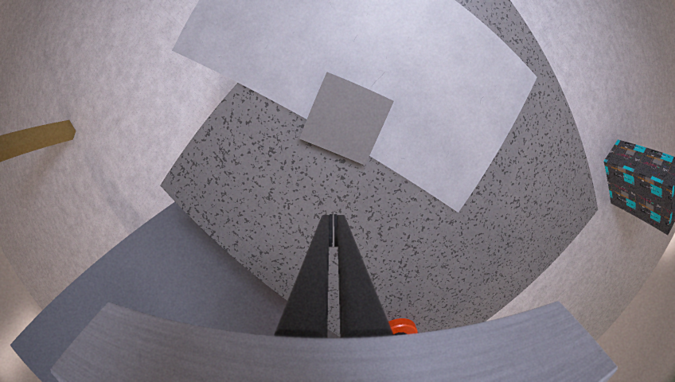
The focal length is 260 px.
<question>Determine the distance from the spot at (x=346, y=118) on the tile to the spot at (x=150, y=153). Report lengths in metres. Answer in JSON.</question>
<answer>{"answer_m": 1.137}</answer>
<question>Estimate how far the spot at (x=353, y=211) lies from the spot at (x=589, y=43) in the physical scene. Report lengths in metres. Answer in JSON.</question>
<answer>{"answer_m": 1.811}</answer>
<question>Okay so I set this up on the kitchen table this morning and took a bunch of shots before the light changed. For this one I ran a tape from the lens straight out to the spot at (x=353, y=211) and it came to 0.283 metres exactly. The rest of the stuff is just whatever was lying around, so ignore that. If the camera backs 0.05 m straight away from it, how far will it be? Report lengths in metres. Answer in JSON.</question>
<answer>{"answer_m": 0.333}</answer>
